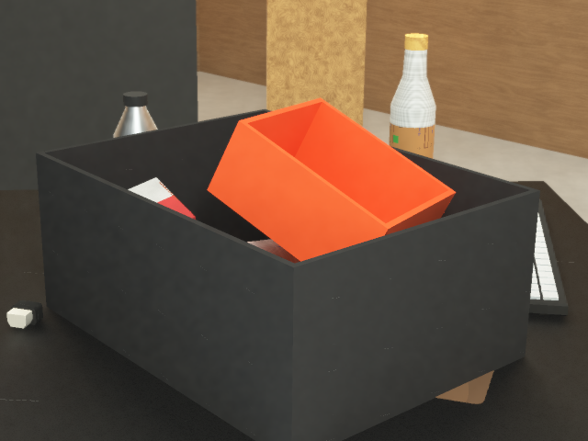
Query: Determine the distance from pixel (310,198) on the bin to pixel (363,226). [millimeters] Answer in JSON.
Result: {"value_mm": 54}
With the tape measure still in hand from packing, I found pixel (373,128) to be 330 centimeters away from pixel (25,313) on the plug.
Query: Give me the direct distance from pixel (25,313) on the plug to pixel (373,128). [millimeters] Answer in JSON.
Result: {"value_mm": 3300}
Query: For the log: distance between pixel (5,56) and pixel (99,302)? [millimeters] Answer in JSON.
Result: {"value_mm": 1370}
